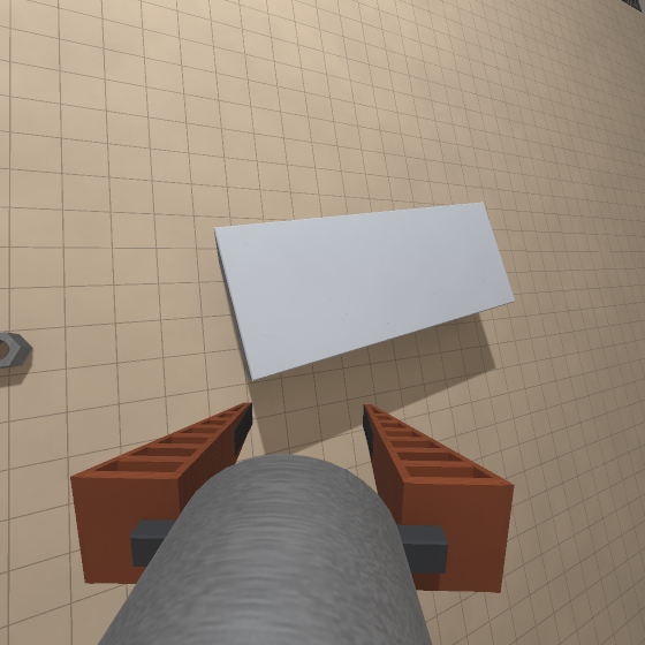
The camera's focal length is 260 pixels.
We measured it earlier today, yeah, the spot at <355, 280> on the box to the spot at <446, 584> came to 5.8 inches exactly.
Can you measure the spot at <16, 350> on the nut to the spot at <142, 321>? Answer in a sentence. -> The distance from the spot at <16, 350> on the nut to the spot at <142, 321> is 2.4 inches.
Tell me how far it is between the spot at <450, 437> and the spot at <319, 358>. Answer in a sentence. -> A straight line from the spot at <450, 437> to the spot at <319, 358> would be 6.8 inches long.
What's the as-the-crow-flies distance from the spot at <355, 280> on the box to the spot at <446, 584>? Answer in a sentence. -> From the spot at <355, 280> on the box to the spot at <446, 584> it is 5.8 inches.
